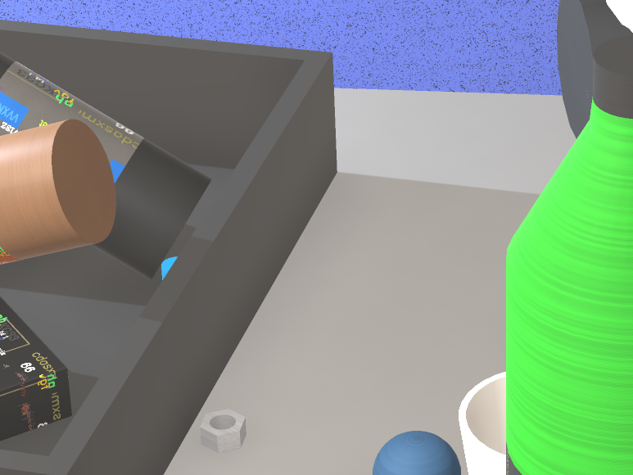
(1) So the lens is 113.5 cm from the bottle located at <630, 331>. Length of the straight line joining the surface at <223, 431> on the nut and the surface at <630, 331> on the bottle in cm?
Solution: 51.4
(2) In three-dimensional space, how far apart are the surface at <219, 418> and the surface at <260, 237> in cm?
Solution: 16.7
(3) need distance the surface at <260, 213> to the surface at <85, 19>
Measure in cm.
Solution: 84.3
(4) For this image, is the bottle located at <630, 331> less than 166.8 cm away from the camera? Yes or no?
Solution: Yes.
